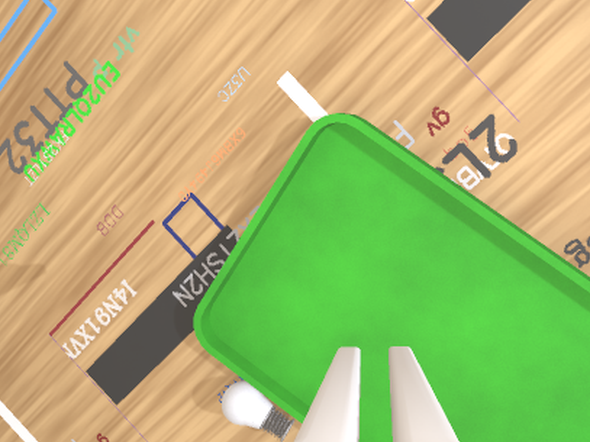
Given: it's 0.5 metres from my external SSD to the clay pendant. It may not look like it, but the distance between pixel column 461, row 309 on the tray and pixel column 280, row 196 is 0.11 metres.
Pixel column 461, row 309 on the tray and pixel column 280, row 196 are 0.11 metres apart.
